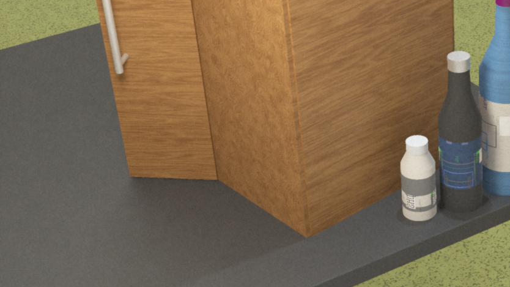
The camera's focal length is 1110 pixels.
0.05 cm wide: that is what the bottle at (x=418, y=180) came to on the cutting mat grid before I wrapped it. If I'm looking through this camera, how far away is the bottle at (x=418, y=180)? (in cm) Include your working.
0.05 cm can't be right, so I'll go by the picture.
True size ~ 4.6 cm
Opposite edges: (401, 178), (435, 177)
Size in the image = sqrt((435 - 401)**2 + (178 - 177)**2) = 34 px
Distance = focal length * true size / size in the image = 1110 * 4.6 / 34 = 150.2 cm
